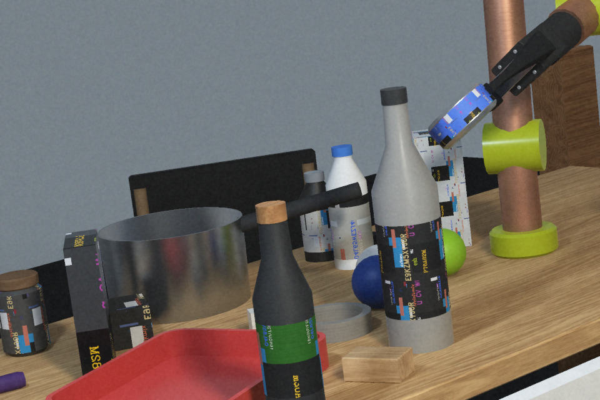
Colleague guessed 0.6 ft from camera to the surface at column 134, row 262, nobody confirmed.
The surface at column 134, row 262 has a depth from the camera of 6.4 ft.
